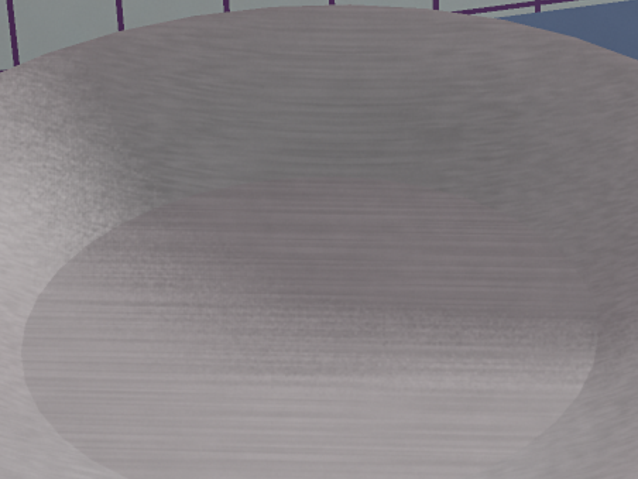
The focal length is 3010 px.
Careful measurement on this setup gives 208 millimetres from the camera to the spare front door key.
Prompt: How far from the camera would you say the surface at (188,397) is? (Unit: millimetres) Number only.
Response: 574

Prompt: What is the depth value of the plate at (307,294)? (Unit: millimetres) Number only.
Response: 602

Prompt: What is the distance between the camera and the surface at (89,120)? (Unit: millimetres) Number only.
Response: 642

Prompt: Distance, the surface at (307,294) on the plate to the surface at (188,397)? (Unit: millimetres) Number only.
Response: 40

